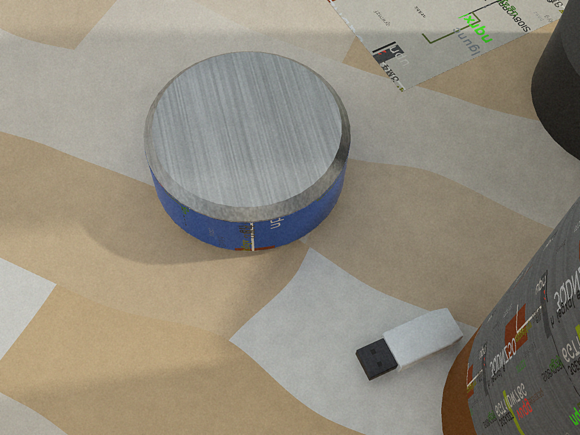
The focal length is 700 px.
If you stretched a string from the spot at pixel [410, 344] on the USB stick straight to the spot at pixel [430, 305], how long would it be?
approx 2.3 centimetres

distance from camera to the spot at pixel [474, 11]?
Approximately 36.4 centimetres.

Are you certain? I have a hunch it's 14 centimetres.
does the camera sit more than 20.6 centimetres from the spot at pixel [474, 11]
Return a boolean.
True

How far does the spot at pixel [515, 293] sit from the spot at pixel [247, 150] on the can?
My estimate is 12.5 centimetres.

